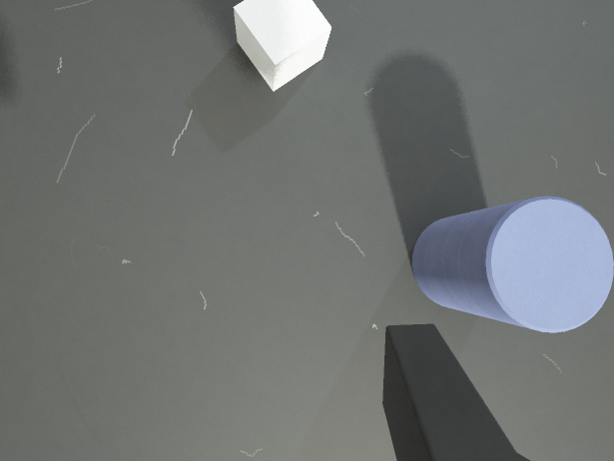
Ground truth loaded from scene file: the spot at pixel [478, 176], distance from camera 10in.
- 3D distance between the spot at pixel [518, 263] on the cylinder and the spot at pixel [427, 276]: 2.5in.
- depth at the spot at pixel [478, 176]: 10in.
